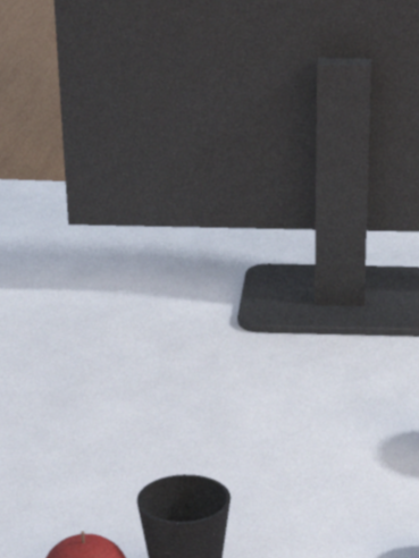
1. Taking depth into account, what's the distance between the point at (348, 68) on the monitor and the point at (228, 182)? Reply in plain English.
approx 0.19 meters
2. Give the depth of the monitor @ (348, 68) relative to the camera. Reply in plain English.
1.65 meters, roughly.
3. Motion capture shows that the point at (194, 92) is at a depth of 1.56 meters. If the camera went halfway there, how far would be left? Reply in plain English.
That would be 0.78 meters.
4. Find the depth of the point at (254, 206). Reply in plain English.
It's 1.6 meters away.
